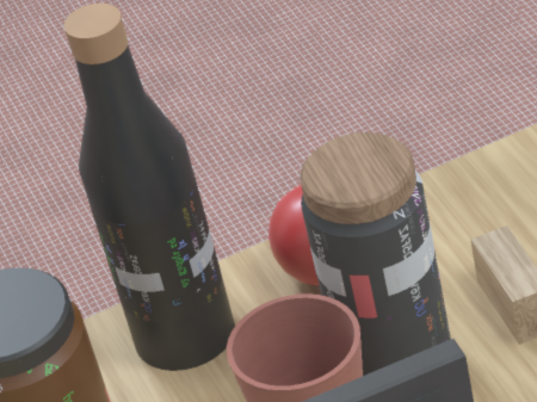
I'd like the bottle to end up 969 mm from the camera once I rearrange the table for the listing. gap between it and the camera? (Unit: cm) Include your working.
Actual span: about 5.8 cm
Edge pixels: (90, 202), (192, 170)
Span in pixels = sqrt((192 - 90)^2 + (202 - 170)^2) = 107 px
Focal length: about 2200 px
Distance = focal length * actual span / span in pixels = 2200 * 5.8 / 107 = 119.3 cm
